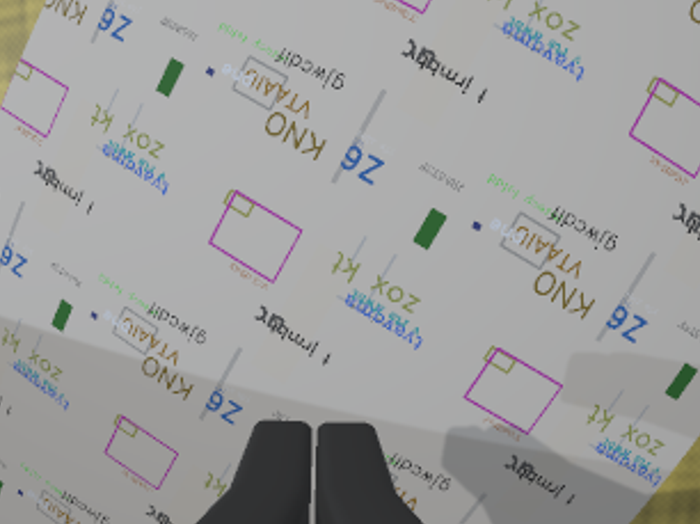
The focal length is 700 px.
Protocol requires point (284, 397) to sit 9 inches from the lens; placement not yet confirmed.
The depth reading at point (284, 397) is 7 inches.
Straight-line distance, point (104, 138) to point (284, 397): 3 inches.
